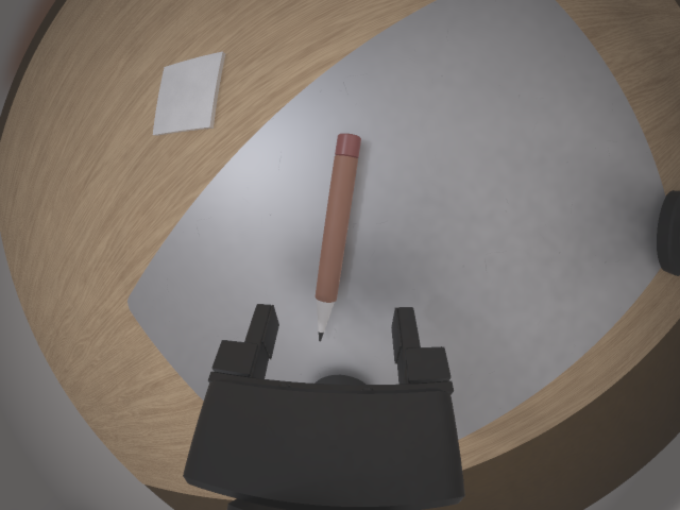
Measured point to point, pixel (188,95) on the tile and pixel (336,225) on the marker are 16.8 centimetres apart.
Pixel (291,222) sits 18.9 centimetres from the camera.
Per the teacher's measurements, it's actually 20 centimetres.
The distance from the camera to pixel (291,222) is 20 centimetres.
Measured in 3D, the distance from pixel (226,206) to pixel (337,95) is 12.2 centimetres.
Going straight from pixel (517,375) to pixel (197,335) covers 31.5 centimetres.
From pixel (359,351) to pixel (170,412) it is 30.3 centimetres.
